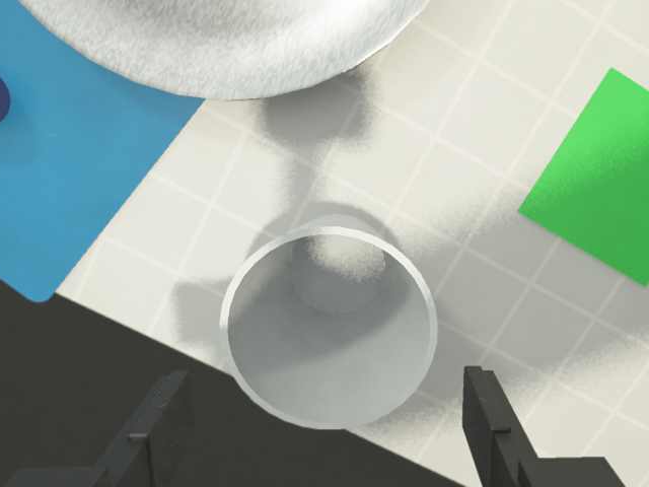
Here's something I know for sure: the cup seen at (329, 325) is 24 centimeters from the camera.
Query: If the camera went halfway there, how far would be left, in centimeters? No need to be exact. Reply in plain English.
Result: It works out to 12 centimeters.
